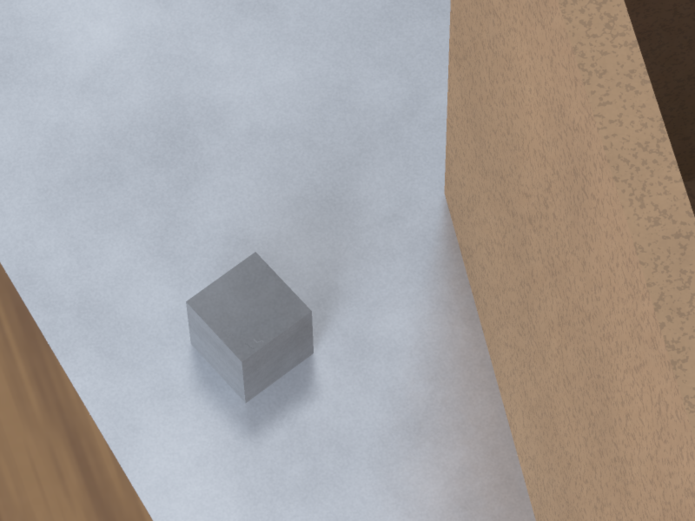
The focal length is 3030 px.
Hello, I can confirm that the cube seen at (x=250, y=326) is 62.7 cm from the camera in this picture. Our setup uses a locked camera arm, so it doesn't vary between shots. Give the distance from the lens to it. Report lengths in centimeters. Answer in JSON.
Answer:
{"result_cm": 62.7}
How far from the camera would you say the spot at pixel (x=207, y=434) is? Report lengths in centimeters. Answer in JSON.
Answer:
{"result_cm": 63.6}
